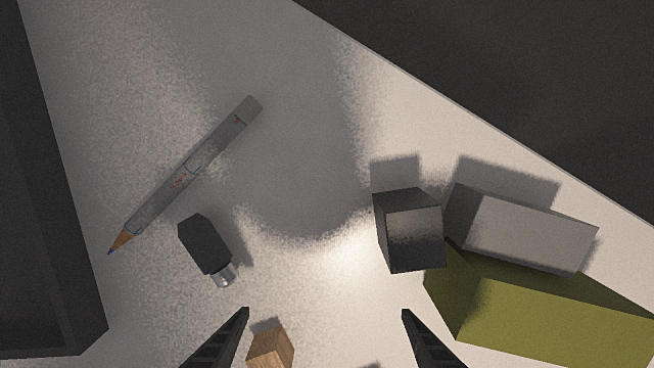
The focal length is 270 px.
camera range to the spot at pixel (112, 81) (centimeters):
15.7
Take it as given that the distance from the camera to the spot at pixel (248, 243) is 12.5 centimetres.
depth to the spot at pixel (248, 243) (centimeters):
12.5
